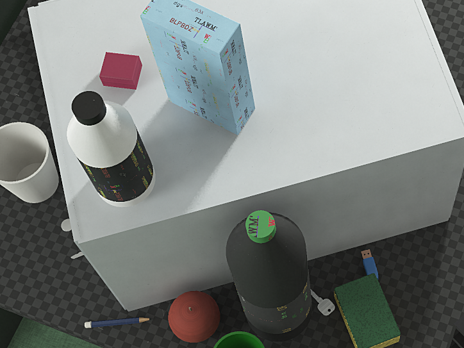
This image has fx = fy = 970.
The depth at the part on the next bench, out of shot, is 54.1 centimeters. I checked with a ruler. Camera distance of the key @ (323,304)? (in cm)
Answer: 127
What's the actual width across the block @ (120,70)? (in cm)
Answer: 4.3
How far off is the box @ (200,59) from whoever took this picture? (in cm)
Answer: 95.7
